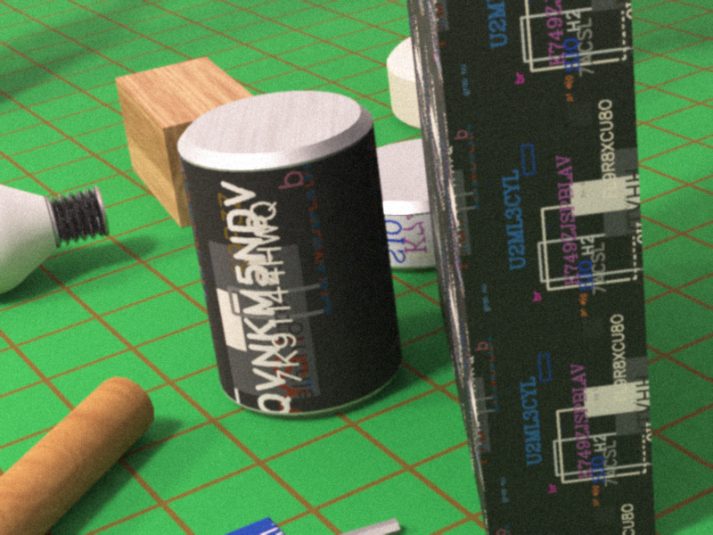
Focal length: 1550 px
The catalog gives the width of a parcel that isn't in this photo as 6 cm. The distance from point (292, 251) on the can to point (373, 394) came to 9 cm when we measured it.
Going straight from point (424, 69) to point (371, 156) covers 7 cm.
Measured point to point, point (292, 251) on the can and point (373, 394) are 9 cm apart.
